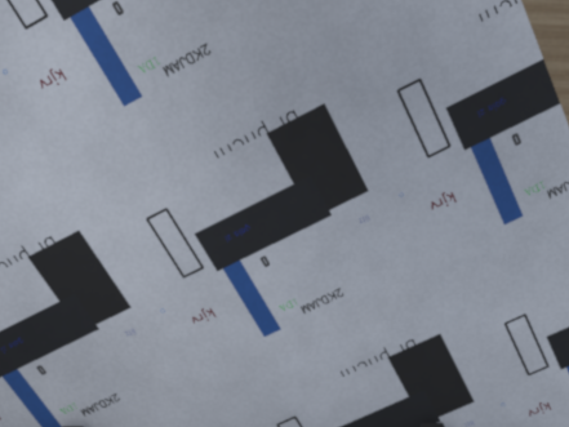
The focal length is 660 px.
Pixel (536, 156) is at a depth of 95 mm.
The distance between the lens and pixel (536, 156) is 95 mm.
